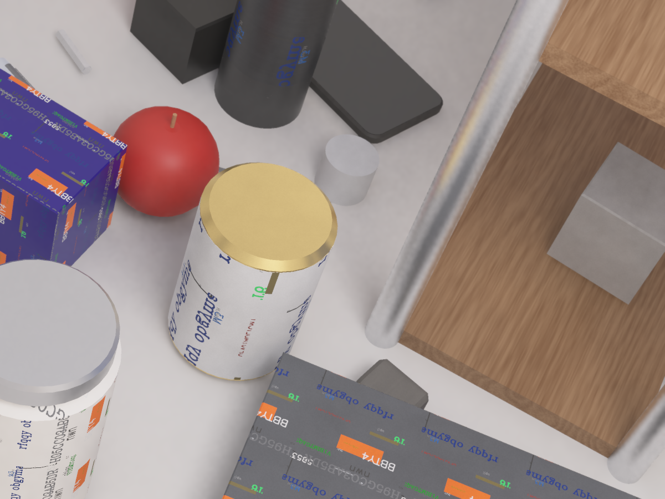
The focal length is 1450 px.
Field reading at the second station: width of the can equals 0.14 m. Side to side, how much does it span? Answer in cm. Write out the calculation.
Real span: about 14.0 cm (as stated)
There's nothing to calculate: the width is 14.0 cm.
